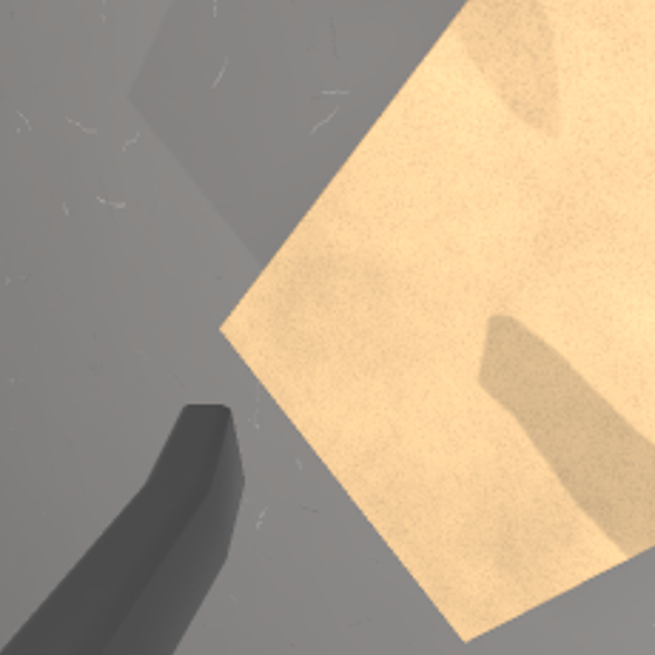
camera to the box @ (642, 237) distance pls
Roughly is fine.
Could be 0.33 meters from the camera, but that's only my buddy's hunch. 0.18 meters
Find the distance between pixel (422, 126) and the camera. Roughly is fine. 0.21 meters
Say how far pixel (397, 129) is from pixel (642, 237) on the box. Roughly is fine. 0.08 meters
